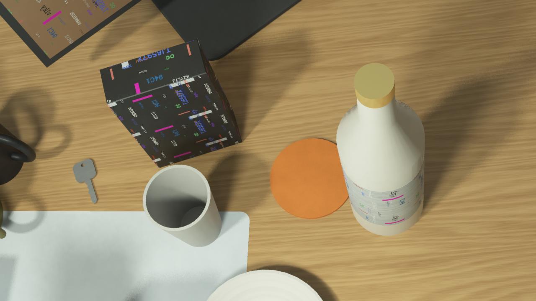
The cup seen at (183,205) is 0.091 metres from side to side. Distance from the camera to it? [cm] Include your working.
Physical size = 9.1 cm, as given
Endpoints: (169, 233), (202, 175)
Size in the image = sqrt((202 - 169)**2 + (233 - 175)**2) = 67 px
Focal length ~ 880 px
Distance = focal length * physical size / size in the image = 880 * 9.1 / 67 = 119.5 cm
